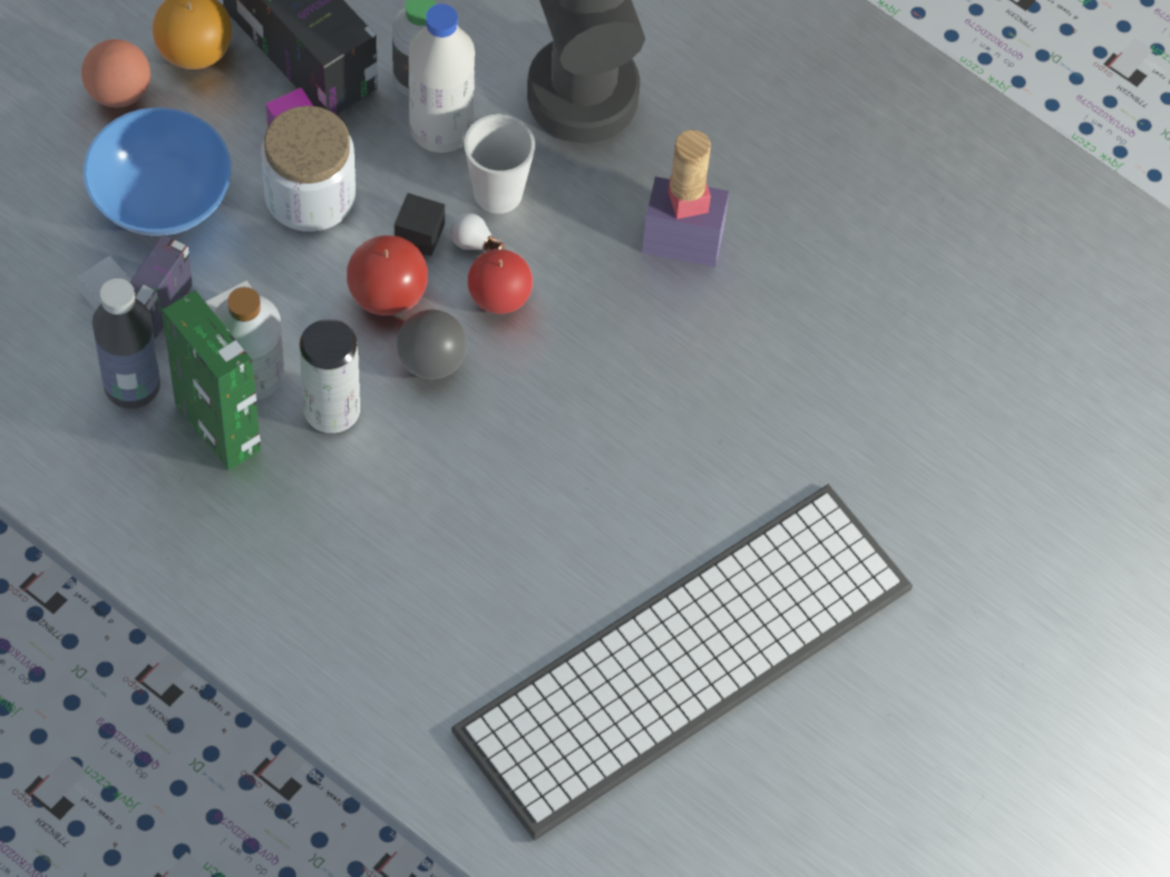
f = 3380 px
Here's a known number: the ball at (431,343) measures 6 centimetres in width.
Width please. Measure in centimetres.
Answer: 6 centimetres.
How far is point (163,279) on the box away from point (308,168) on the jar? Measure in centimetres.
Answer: Around 16 centimetres.
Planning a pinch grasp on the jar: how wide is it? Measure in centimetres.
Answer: Around 8 centimetres.
